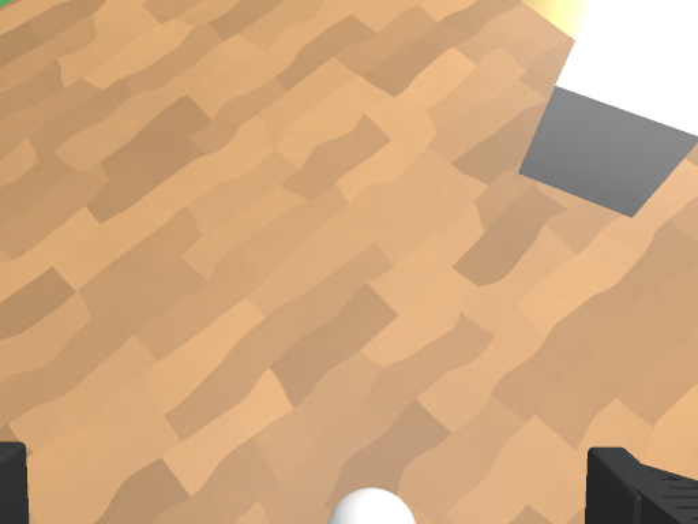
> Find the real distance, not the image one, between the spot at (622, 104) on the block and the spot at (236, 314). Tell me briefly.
Approximately 115 mm.
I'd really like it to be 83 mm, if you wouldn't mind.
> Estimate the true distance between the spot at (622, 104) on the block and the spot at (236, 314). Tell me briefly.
roughly 115 mm
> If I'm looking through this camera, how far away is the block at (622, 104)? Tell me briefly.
148 mm, roughly.
